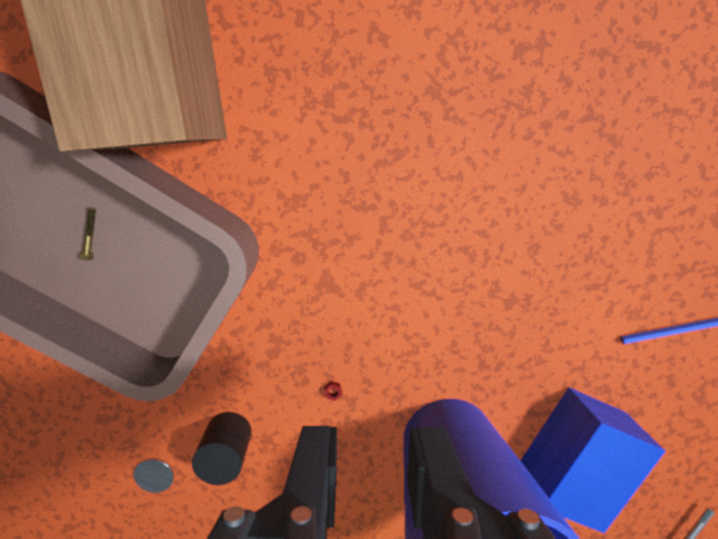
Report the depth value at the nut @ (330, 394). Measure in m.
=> approximately 0.276 meters
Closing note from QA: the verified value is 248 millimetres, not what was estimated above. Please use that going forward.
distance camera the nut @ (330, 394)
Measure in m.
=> 0.248 meters
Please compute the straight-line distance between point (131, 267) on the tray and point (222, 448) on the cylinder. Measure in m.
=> approximately 0.098 meters
